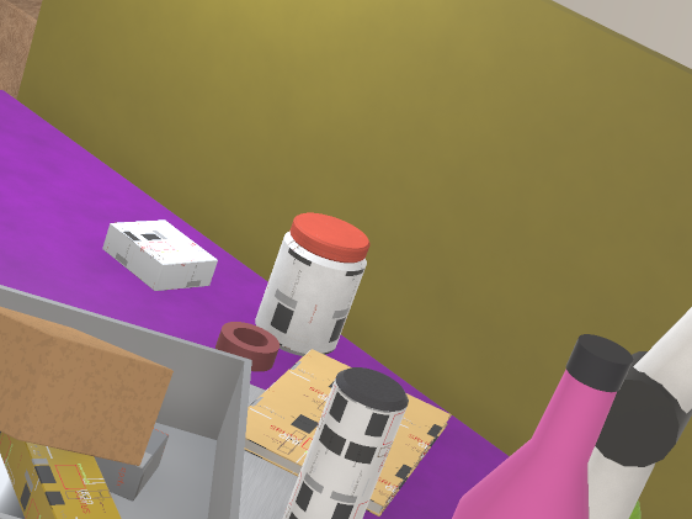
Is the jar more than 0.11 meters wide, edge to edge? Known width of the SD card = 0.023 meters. No.
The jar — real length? ~0.13 meters.
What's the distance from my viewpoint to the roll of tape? ~1.39 meters.
